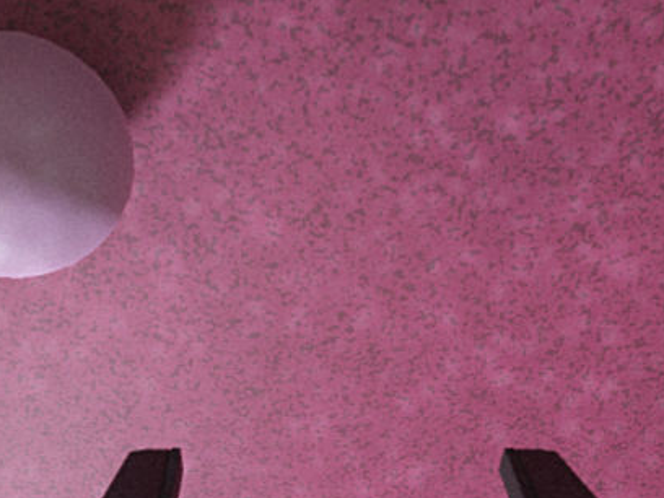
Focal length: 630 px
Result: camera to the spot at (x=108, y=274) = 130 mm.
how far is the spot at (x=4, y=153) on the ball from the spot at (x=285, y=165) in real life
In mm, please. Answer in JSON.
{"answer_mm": 53}
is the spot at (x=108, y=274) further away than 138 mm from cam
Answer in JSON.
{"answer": false}
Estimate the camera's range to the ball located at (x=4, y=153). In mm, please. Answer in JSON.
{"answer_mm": 79}
